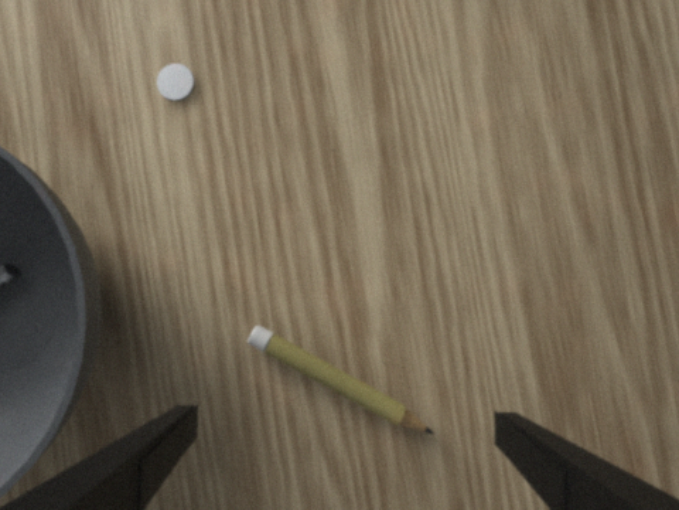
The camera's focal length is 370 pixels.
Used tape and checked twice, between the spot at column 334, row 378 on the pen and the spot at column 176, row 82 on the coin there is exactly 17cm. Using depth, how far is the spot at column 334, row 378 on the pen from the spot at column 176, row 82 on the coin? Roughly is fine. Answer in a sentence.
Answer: I'll go with the given 17cm.
